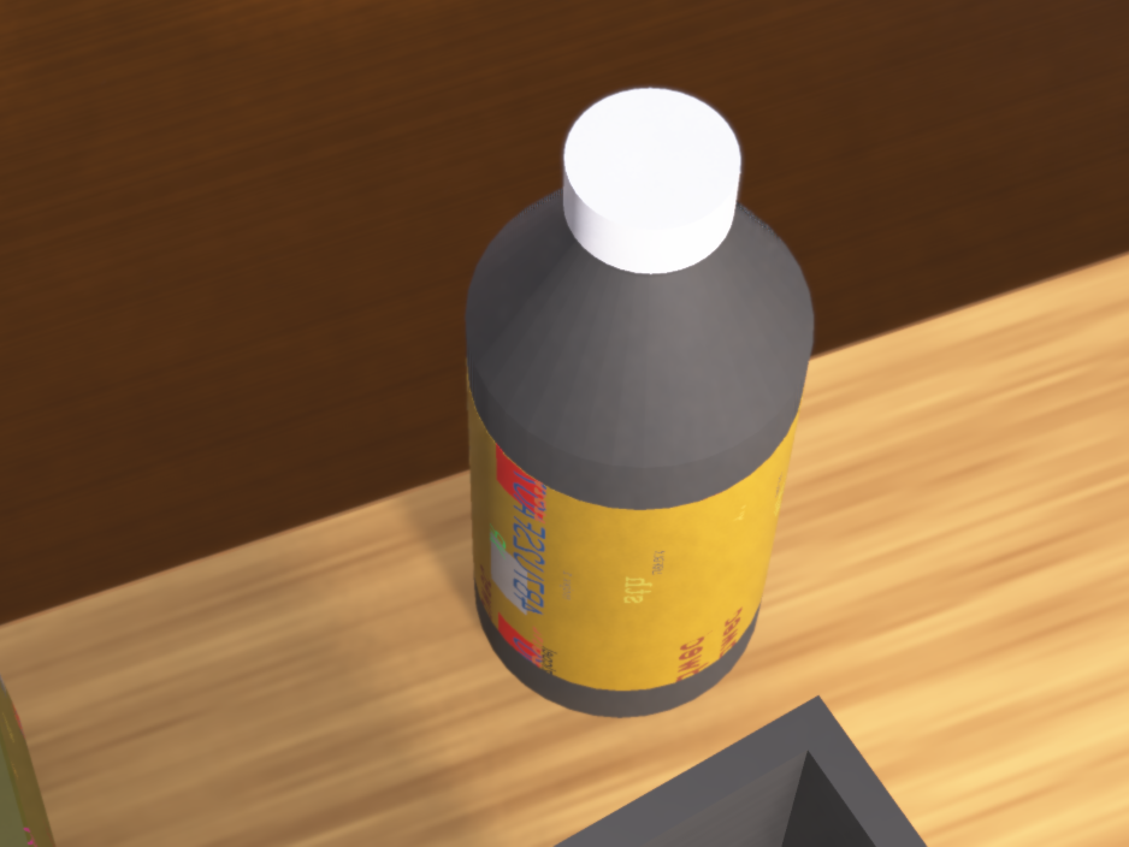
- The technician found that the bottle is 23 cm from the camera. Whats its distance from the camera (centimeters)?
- 23 cm.
